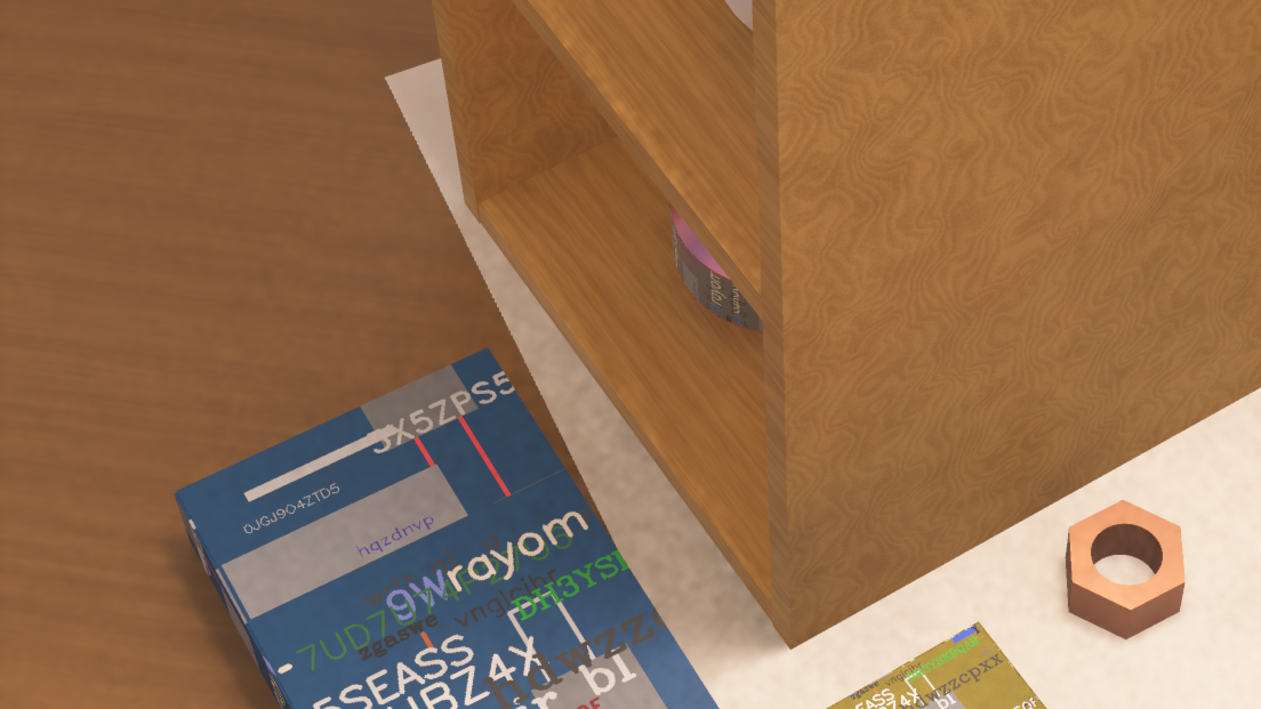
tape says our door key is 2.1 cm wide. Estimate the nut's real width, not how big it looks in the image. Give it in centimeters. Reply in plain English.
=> Just about 4 cm.
